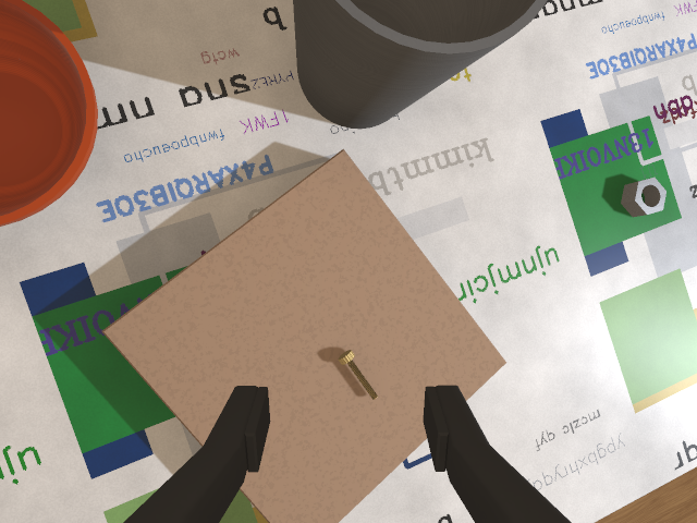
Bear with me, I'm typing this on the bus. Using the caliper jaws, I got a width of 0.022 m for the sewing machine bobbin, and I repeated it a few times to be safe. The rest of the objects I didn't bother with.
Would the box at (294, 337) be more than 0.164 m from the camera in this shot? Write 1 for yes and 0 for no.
1
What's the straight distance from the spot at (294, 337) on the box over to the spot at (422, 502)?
0.113 m.
